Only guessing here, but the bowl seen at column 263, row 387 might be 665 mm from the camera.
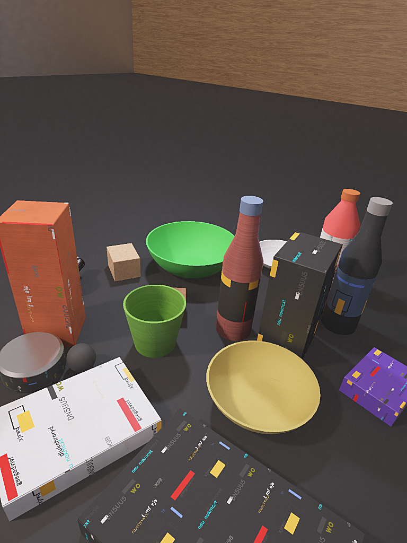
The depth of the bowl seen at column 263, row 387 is 508 mm.
